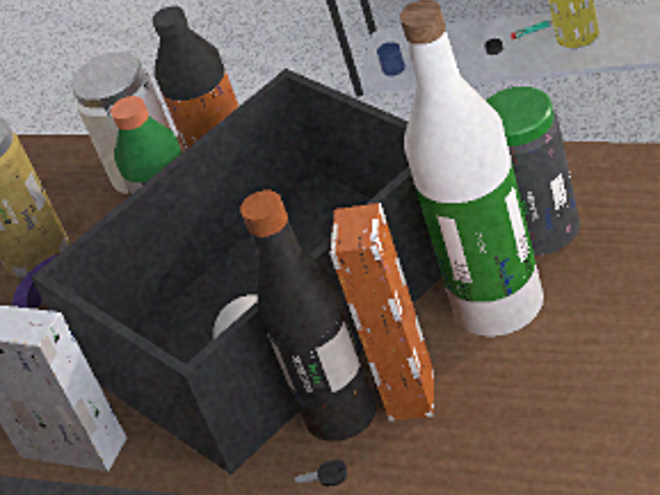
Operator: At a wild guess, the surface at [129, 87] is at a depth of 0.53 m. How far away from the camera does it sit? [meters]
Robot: 1.54
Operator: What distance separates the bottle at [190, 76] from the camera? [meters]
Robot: 1.51
